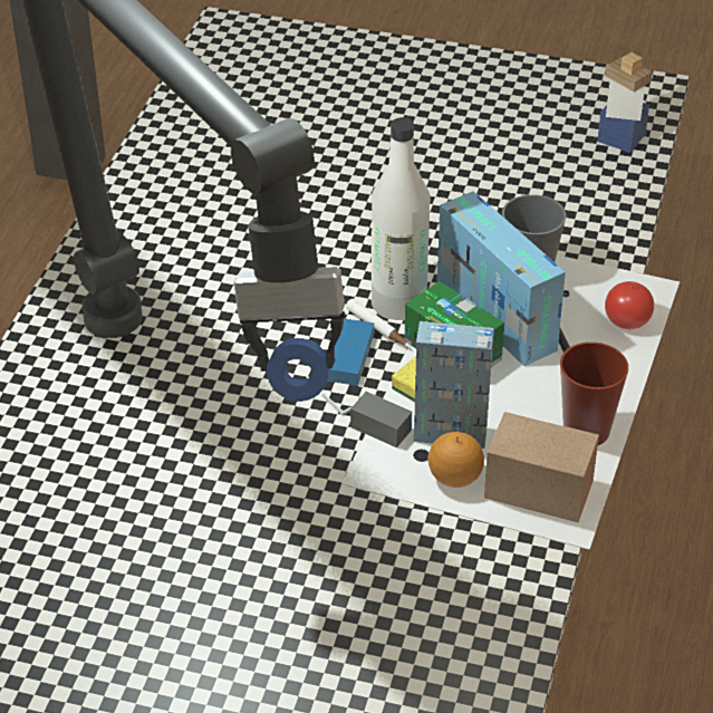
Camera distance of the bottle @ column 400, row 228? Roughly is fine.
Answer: 8 feet
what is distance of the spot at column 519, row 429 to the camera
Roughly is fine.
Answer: 7 feet
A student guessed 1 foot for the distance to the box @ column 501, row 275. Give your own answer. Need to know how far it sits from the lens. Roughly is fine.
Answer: 8 feet
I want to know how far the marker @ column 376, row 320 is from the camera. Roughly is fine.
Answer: 8 feet
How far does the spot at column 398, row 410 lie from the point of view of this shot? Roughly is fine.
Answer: 7 feet
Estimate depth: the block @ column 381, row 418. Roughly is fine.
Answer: 7 feet
